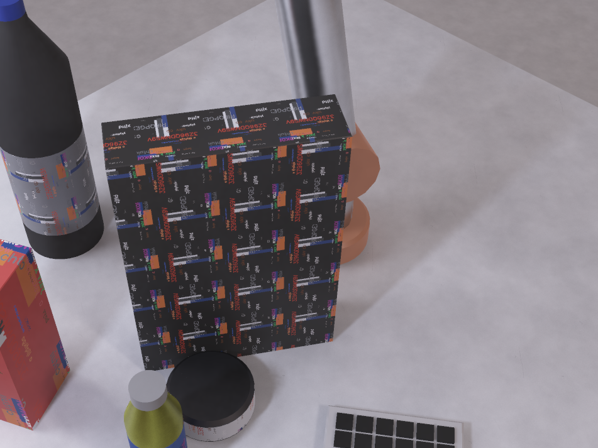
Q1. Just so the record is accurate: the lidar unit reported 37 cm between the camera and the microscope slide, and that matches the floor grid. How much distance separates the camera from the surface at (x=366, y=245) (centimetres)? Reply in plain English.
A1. It's 96.1 centimetres away.

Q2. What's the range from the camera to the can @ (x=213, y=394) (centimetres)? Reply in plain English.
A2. Close to 77.9 centimetres.

